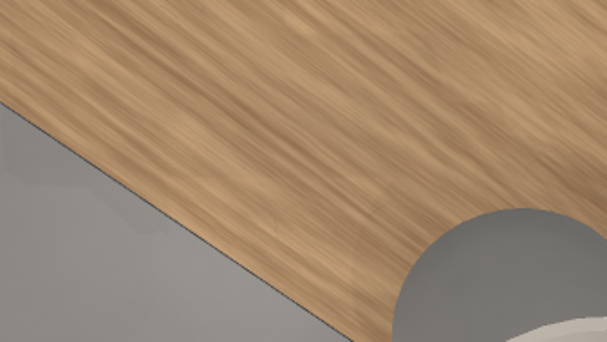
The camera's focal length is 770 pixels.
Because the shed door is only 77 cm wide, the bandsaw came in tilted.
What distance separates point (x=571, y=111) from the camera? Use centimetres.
Roughly 24.9 cm
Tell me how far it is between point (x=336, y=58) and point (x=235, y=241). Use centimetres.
Roughly 7.1 cm
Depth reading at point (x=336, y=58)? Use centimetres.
Roughly 25.4 cm
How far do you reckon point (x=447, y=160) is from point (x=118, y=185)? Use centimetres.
Roughly 11.1 cm
